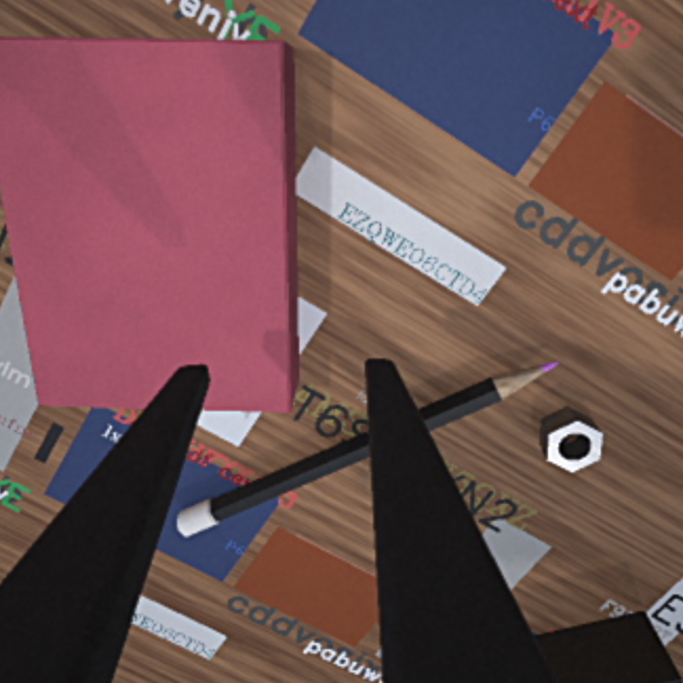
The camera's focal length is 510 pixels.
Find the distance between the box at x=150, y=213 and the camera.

12.6 centimetres

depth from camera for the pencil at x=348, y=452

17.2 centimetres

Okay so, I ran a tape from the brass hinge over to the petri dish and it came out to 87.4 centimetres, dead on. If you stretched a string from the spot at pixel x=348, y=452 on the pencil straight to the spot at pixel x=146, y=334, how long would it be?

7.2 centimetres

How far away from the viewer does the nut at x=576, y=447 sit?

17.2 centimetres

